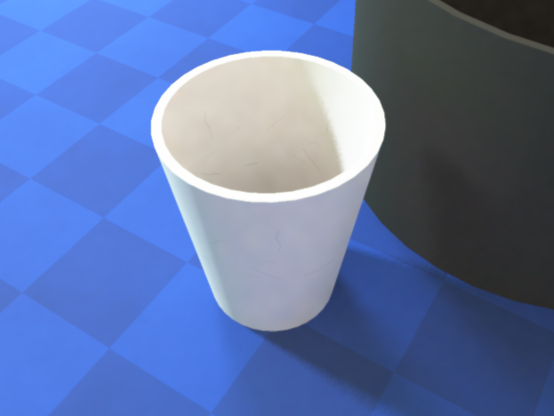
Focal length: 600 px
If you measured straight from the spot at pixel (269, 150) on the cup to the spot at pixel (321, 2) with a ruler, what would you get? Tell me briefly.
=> Estimated: 210 mm.
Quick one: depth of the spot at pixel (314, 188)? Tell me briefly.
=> Close to 173 mm.
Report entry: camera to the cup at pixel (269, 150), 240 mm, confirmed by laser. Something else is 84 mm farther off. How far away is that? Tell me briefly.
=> Going by the figure you gave, it's 324 mm.
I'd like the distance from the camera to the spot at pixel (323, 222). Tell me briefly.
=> The depth is 183 mm.
